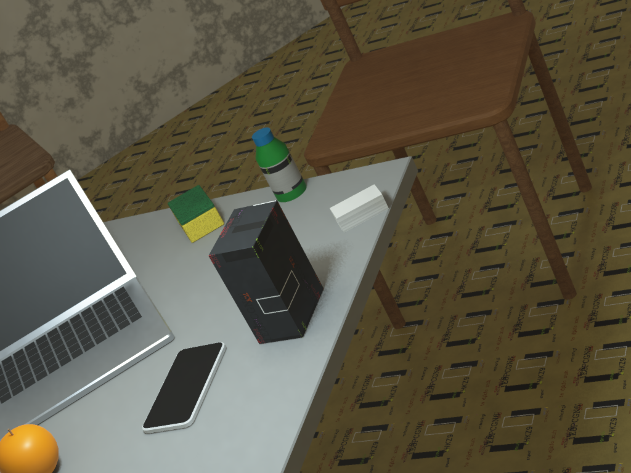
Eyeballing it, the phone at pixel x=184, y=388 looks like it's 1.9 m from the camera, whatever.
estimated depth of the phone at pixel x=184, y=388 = 1.59 m
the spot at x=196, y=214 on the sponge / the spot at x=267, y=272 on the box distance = 0.39 m
